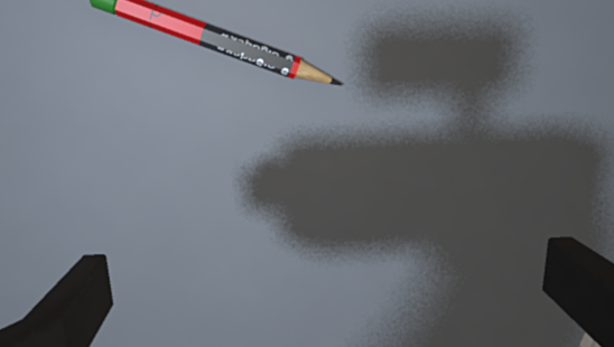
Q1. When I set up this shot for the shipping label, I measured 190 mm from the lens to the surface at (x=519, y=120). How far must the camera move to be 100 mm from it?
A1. 90 mm

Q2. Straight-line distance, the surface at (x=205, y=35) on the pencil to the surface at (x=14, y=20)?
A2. 73 mm

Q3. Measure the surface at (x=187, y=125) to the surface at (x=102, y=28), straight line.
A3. 48 mm

